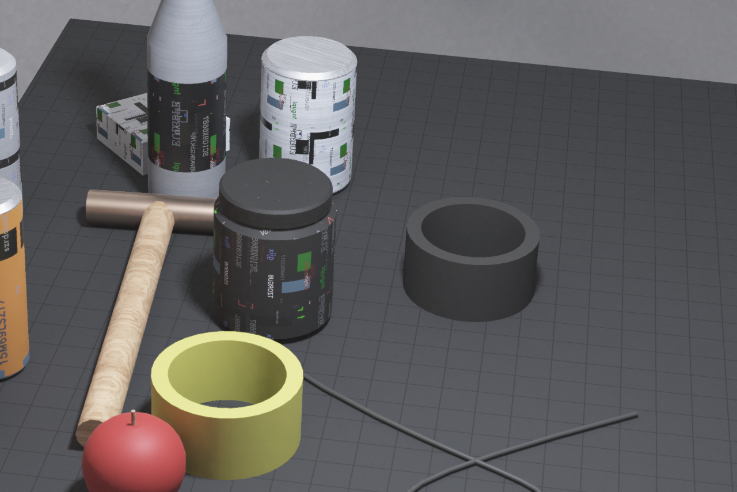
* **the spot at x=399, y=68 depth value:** 1.76 metres
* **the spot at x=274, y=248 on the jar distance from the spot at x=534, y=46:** 2.5 metres
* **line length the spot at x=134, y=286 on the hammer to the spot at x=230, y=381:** 0.12 metres
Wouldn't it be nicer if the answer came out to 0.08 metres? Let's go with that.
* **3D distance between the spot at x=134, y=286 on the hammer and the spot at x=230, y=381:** 0.12 metres
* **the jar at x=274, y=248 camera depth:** 1.33 metres
